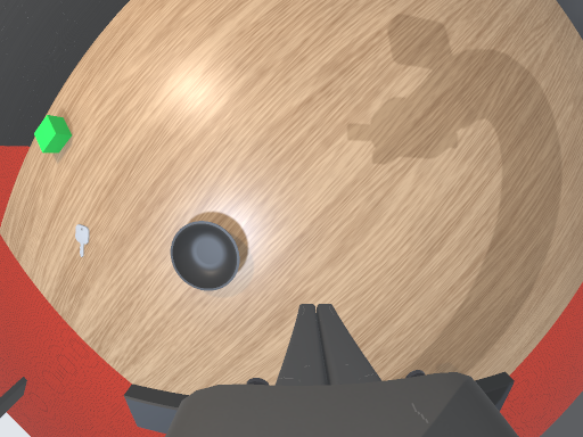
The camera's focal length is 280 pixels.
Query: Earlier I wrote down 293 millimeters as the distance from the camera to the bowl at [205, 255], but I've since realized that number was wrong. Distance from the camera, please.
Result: 343 millimeters
